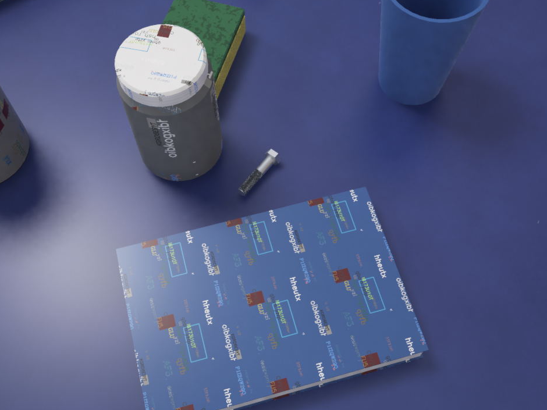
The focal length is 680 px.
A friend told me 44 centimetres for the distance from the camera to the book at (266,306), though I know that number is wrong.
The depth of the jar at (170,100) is 45 centimetres.
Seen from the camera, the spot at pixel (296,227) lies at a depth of 51 centimetres.
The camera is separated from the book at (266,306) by 48 centimetres.
